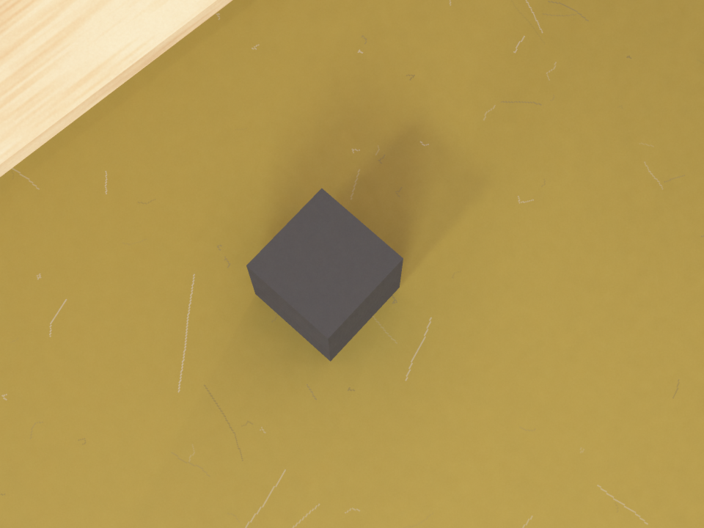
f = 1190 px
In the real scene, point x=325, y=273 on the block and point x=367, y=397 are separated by 3.9 cm, point to point.
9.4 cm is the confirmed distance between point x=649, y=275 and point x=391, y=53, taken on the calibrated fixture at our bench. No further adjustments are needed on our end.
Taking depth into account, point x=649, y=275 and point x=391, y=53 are 9.4 cm apart.
